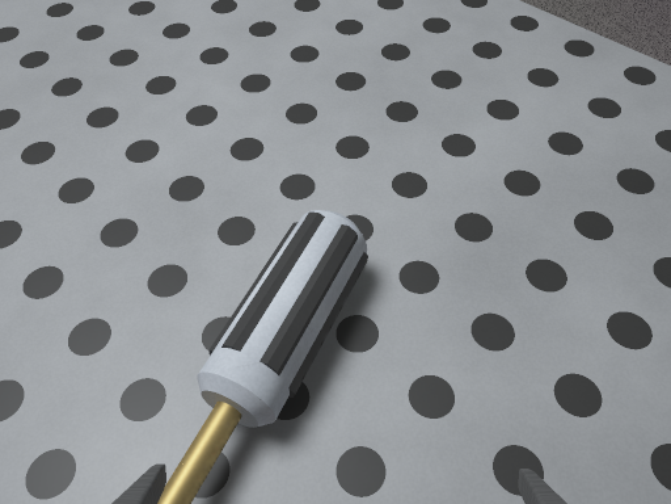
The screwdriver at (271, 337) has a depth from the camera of 14 cm.
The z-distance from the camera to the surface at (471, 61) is 24 cm.
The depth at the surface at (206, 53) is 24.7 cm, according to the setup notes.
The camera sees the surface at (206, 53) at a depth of 24.7 cm.
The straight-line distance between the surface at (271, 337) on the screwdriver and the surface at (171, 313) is 4.4 cm.
